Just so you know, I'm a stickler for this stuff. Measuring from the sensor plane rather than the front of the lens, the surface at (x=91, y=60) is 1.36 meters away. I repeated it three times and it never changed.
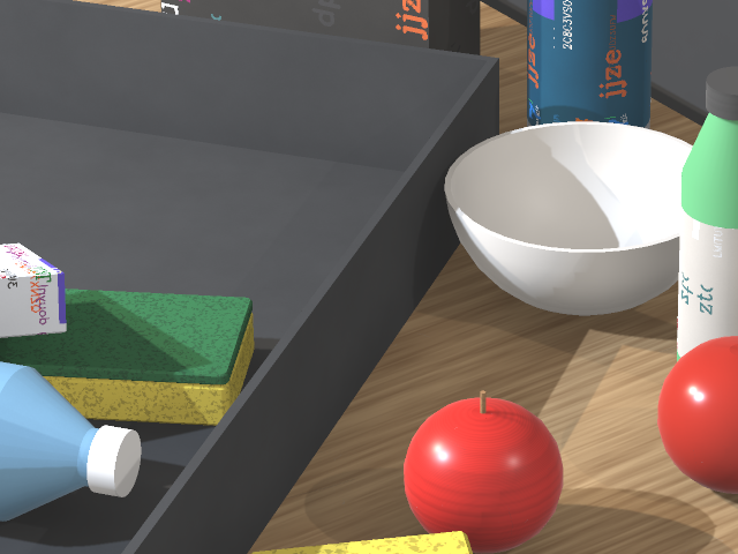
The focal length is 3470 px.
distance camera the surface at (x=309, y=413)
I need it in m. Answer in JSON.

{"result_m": 1.15}

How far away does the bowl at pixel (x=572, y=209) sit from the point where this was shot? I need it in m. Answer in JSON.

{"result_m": 1.28}

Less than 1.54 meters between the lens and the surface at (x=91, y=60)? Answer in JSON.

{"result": true}

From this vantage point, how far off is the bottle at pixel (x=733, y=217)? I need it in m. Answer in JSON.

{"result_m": 1.15}

